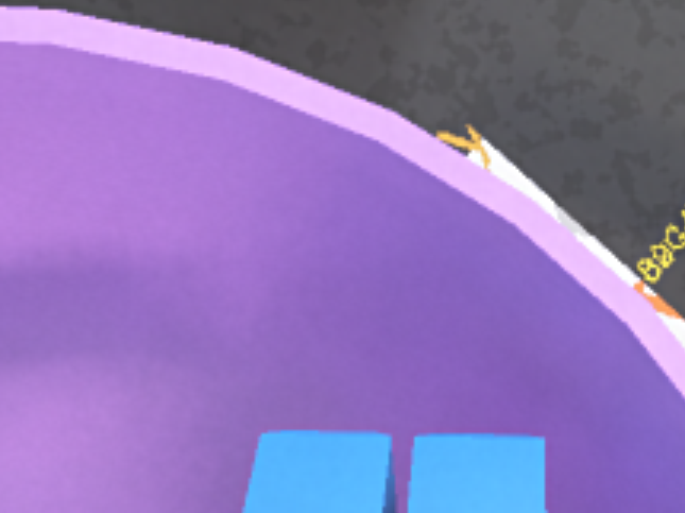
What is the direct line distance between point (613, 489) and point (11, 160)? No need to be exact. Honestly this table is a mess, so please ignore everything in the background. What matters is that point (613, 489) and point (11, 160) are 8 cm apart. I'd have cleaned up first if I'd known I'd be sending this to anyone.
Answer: Straight line: 8 cm.
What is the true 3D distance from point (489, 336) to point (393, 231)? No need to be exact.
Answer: It comes to 2 cm.
